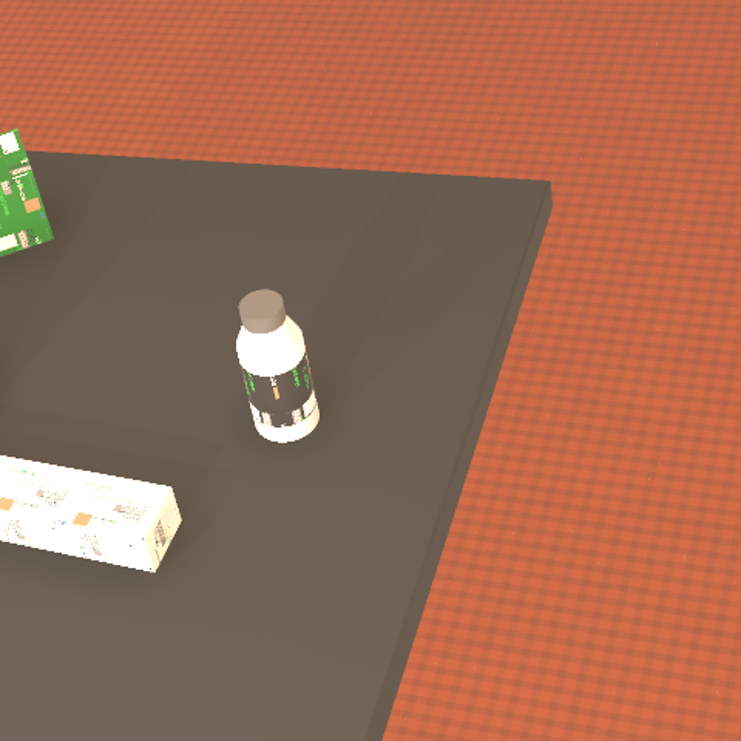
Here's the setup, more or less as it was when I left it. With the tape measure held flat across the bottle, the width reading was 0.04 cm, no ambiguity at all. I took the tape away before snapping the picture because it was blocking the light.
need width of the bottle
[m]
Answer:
About 0.04 meters, going by the photo. Is 0.04 cm a typo?
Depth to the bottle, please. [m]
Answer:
Around 1.26 meters.
